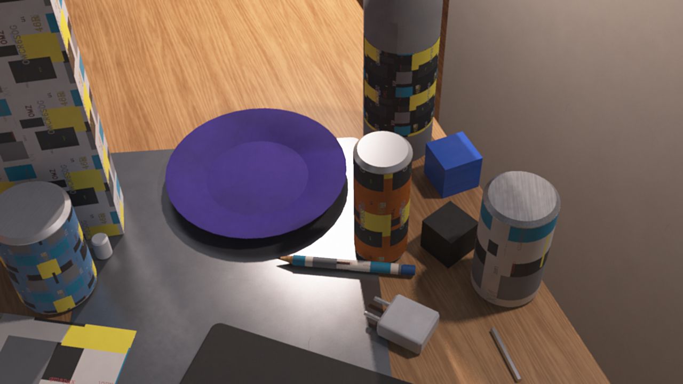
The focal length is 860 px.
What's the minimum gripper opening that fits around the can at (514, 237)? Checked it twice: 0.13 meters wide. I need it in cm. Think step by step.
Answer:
Real size ≈ 13.0 cm, as given
No estimate is needed, so the answer is 13.0 cm.
